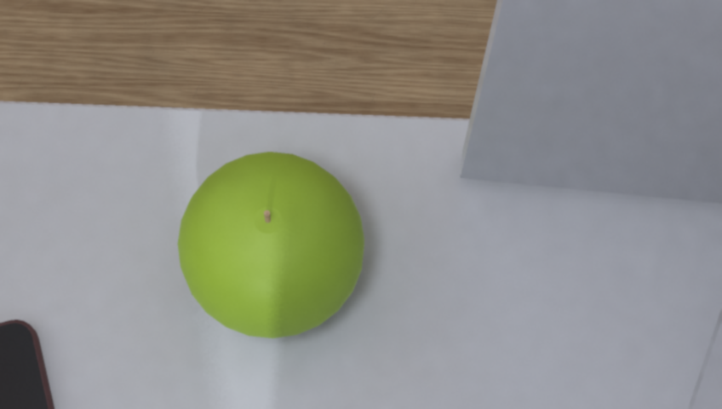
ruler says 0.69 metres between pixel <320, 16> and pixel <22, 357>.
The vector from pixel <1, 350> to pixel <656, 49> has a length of 0.29 metres.
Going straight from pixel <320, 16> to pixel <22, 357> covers 0.69 metres.
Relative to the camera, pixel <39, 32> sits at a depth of 1.25 metres.
